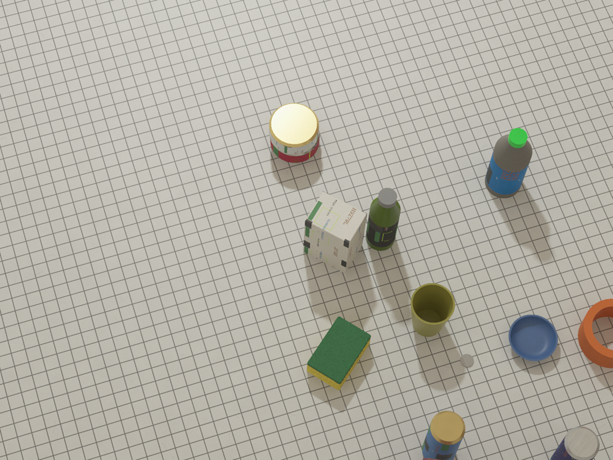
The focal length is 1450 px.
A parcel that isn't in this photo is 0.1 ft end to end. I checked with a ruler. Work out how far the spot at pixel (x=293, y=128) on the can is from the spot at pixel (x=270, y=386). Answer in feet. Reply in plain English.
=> 1.4 ft
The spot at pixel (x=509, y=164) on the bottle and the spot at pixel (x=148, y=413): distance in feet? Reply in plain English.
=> About 2.3 ft apart.
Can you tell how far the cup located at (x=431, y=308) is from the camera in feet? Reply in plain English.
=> Roughly 7.9 ft from the viewpoint.
